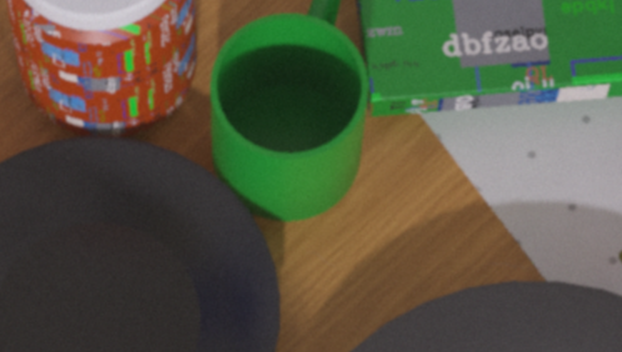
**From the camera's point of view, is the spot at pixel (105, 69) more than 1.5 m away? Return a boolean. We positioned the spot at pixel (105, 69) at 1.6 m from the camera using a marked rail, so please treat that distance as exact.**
true

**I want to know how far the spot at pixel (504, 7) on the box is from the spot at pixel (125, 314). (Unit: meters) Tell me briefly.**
0.3 m

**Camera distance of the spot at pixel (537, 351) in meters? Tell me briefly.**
Depth: 1.7 m.

